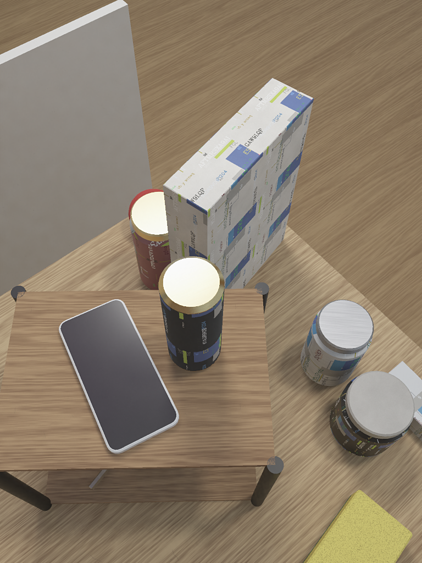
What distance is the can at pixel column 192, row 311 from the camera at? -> I'd estimate 0.426 meters.
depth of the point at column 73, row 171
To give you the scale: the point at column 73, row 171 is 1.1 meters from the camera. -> The stated value is 1.1 meters.
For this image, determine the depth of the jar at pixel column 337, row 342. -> The camera is 0.642 meters from the jar at pixel column 337, row 342.
